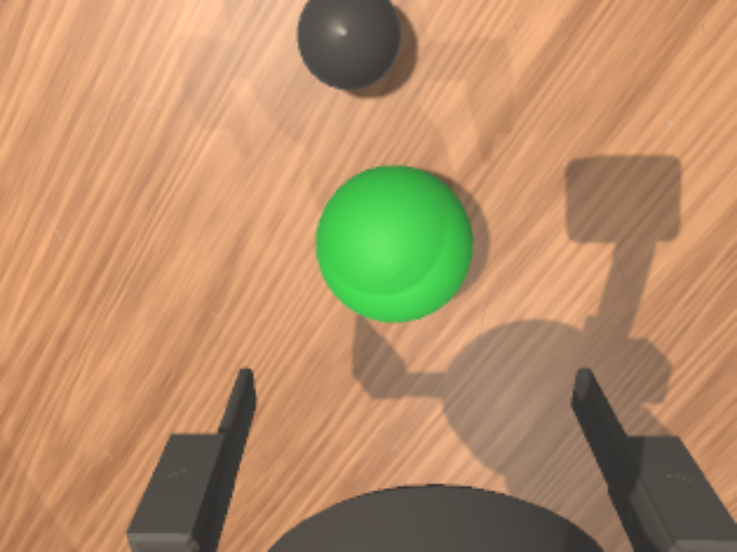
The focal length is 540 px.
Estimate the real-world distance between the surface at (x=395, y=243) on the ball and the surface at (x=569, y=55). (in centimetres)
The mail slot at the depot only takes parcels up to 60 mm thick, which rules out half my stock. I get 12 cm.
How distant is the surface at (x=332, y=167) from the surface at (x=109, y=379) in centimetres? About 17.4 cm.
